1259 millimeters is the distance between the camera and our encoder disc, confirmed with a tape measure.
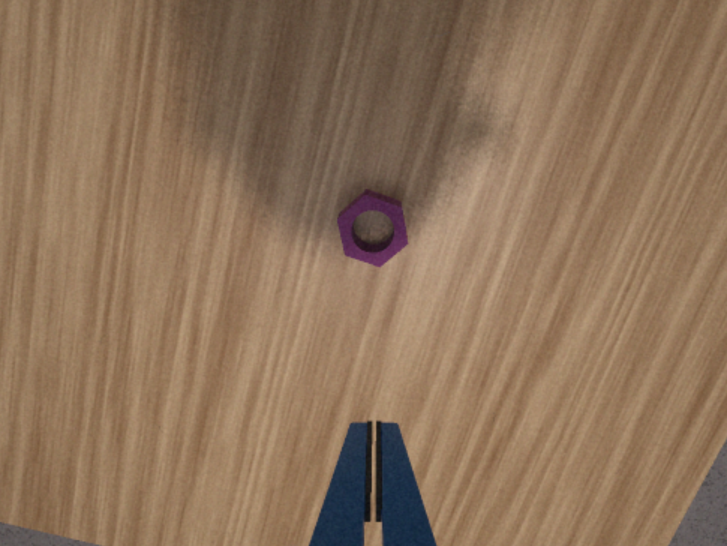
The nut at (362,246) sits 255 millimeters from the camera.
